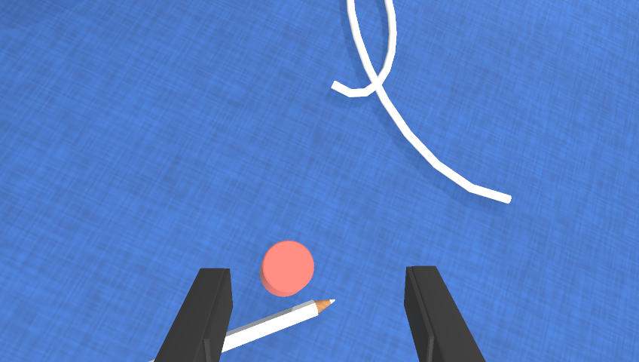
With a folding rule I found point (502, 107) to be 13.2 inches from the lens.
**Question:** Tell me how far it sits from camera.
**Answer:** 13.2 inches

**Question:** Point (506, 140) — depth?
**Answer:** roughly 12.9 inches

